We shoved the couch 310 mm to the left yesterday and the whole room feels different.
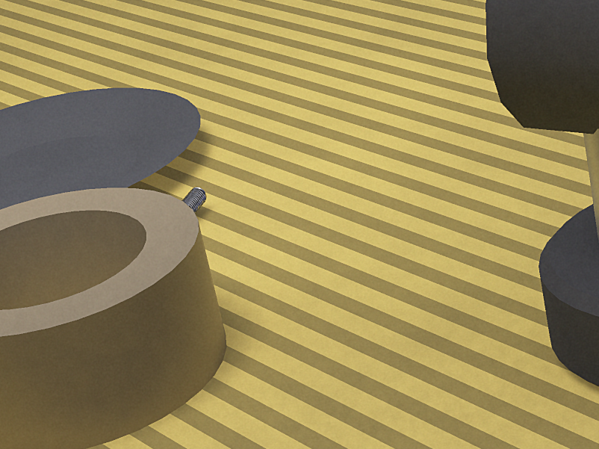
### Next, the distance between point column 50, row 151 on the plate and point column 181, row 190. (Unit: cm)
9.5 centimetres.

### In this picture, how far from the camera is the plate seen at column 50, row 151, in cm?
88.5 centimetres.

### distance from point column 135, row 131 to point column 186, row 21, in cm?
17.5 centimetres.

